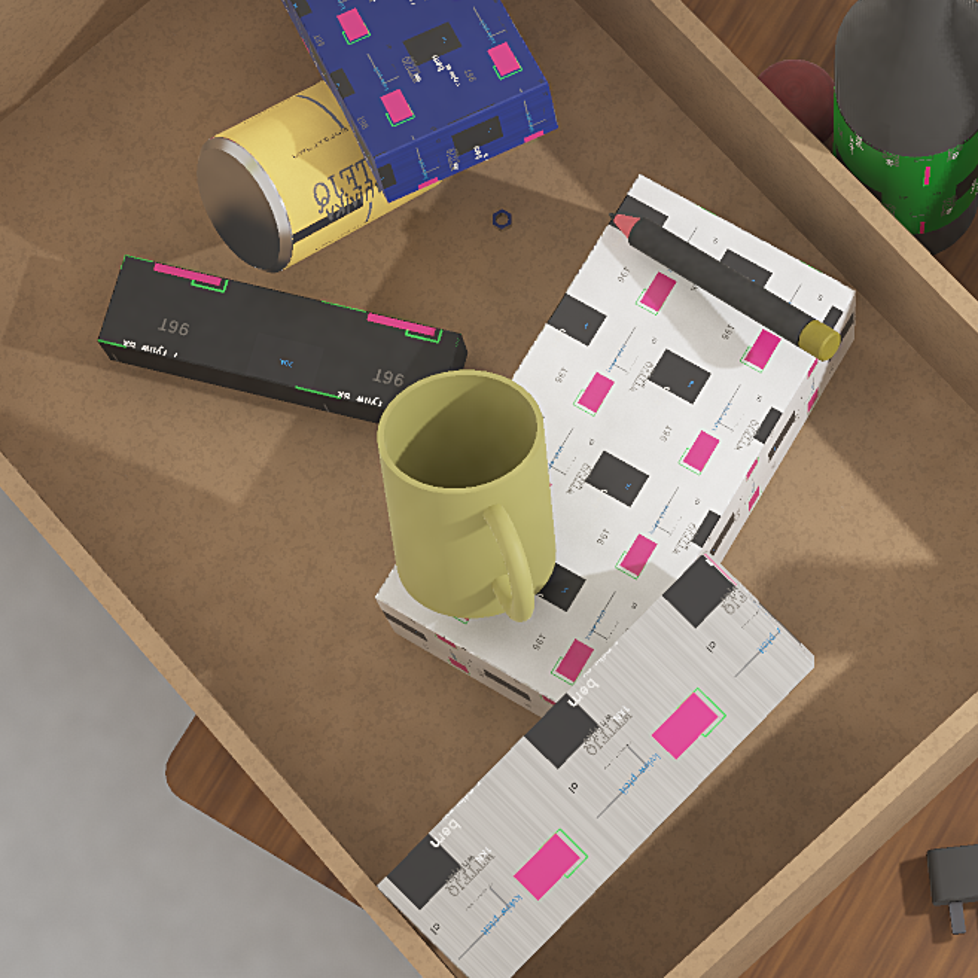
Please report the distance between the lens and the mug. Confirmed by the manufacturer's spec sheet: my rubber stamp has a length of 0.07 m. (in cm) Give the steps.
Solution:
Actual span ≈ 11.4 cm
Edges: (454, 371), (478, 617)
Span in the image = √((478 − 454)² + (617 − 371)²) = 247 px
Focal length ≈ 3240 px
Distance = focal length × actual span ÷ span in the image = 3240 × 11.4 ÷ 247 = 149.5 cm
